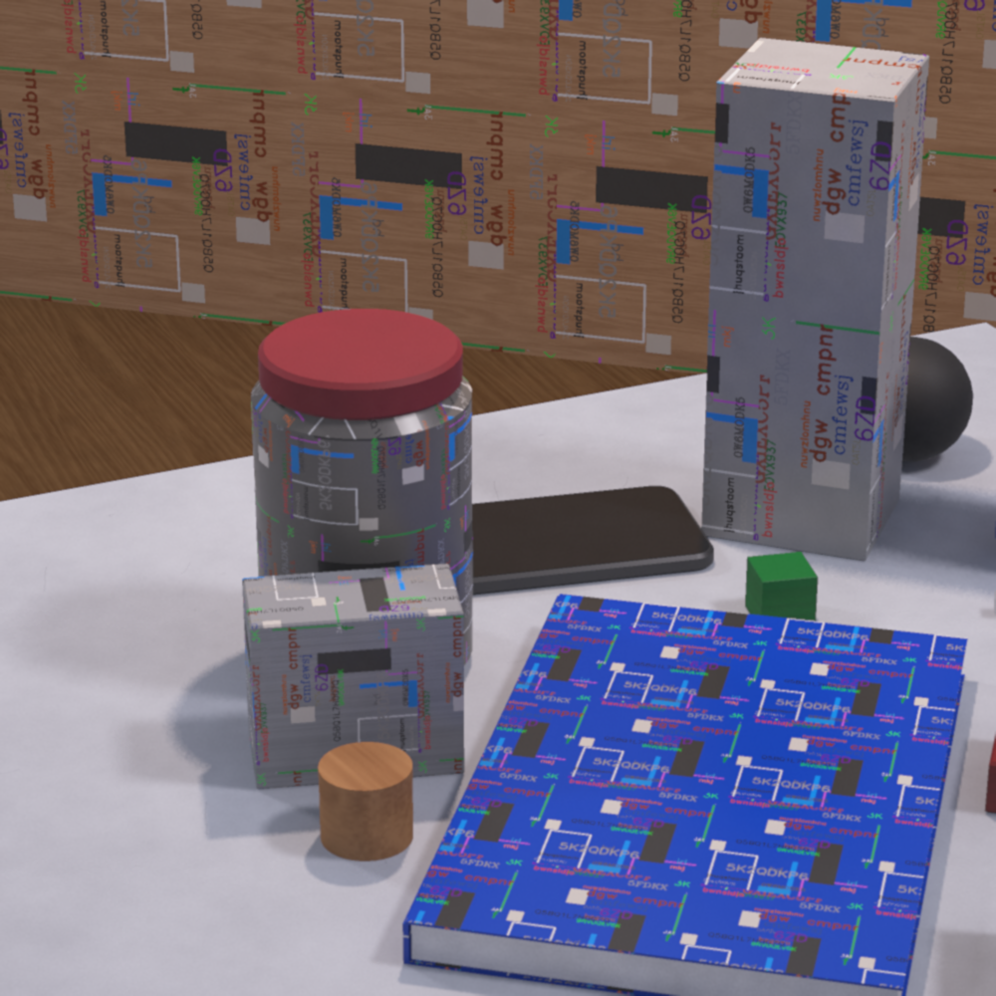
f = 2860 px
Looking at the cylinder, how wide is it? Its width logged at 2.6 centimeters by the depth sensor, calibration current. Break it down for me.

True size ~ 2.6 cm (as stated)
Answer: 2.6 cm
